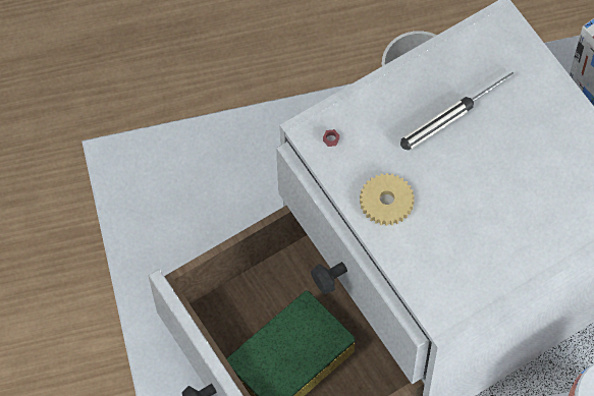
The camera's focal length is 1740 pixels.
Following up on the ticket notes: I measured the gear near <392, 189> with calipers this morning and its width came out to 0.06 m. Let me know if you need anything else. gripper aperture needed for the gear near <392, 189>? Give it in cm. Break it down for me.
Actual size ≈ 6.0 cm, as given
So the width is 6.0 cm.
